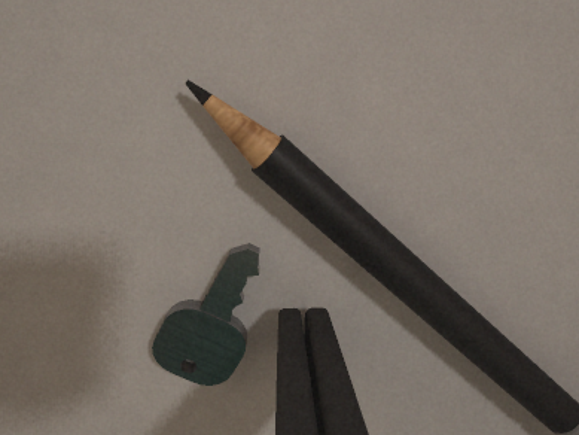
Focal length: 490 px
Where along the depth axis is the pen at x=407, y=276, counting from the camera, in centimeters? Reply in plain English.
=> About 9.6 cm from the camera.
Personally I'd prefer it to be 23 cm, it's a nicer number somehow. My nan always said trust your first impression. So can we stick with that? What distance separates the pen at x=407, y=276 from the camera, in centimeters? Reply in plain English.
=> Roughly 9.6 cm from the viewpoint.
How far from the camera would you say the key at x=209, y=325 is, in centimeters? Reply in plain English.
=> I'd estimate 10.8 cm.
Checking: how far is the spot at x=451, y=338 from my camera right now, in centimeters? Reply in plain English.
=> 10.2 cm, roughly.
